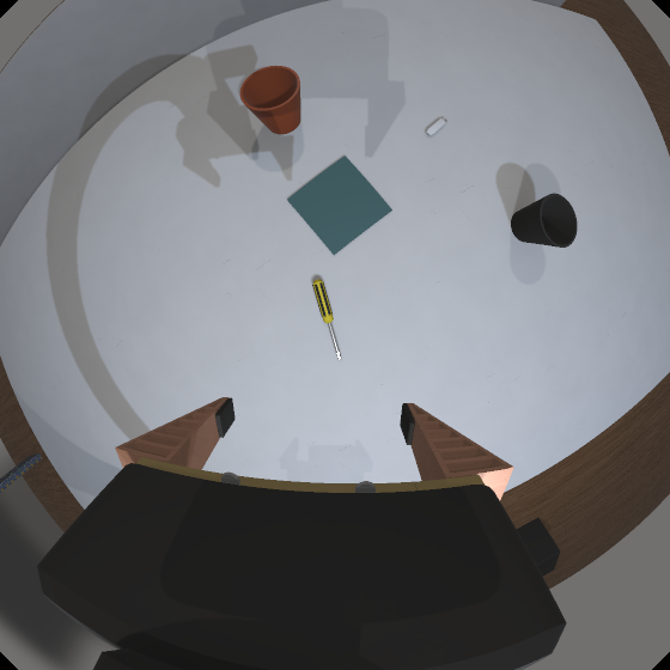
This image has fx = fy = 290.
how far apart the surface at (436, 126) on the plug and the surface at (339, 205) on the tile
Roughly 18.3cm

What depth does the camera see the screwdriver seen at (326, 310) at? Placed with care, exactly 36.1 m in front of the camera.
Roughly 36.1cm. The 36.1 m figure must have the wrong number or unit.

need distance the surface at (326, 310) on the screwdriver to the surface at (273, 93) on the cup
Roughly 30.1cm

